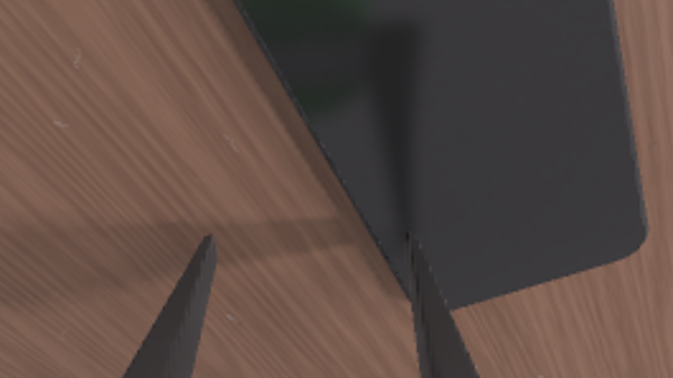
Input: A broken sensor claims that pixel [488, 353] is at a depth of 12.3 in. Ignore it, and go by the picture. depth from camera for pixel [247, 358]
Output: The z-distance from the camera to pixel [247, 358] is 8.8 in.
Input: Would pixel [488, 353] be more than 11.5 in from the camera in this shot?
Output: No.
